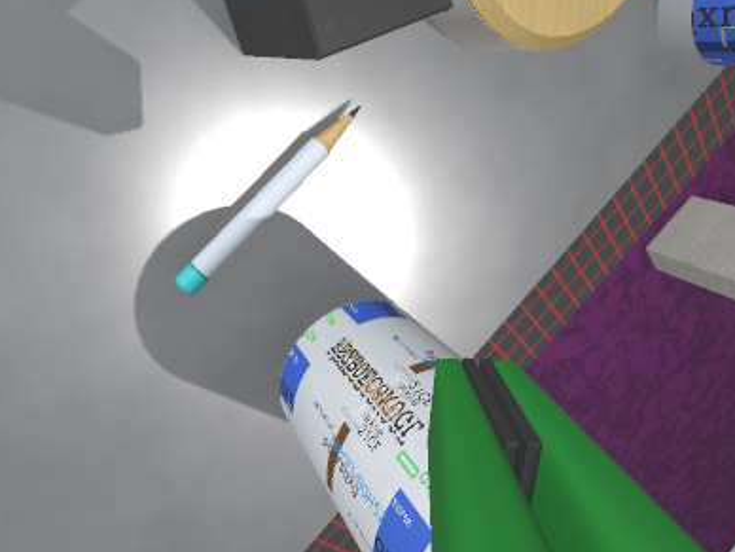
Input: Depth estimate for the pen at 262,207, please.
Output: Depth: 6.5 in.
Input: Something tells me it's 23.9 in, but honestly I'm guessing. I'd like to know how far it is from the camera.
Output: Somewhere near 6.5 in.
